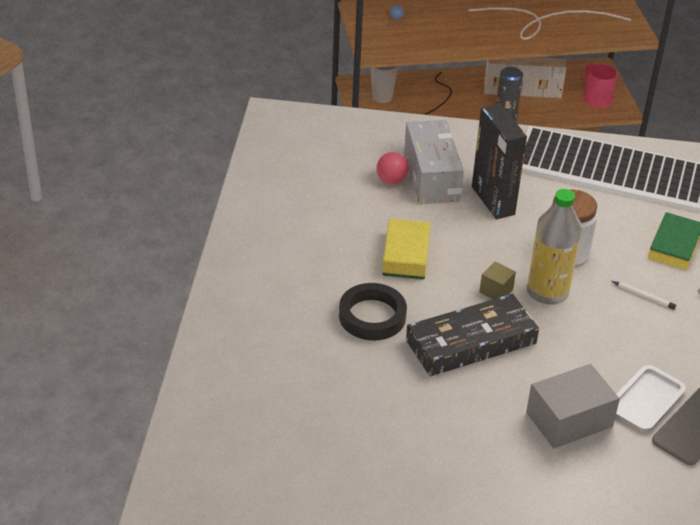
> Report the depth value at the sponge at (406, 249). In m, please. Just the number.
2.27
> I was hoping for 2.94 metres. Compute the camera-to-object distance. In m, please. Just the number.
2.27
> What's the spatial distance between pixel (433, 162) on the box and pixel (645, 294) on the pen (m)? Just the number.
0.43
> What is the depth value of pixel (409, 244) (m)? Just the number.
2.28
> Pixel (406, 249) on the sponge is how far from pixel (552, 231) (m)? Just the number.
0.26
